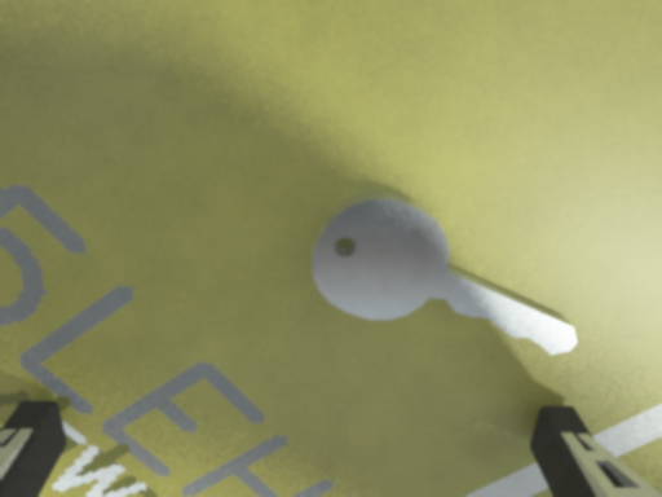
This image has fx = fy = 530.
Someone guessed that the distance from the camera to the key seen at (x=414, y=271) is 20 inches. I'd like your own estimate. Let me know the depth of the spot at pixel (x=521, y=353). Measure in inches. Looks like 4.4 inches.
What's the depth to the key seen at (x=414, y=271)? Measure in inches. It's roughly 3.9 inches from the lens.
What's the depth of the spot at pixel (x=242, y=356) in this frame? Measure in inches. 4.4 inches from the camera.
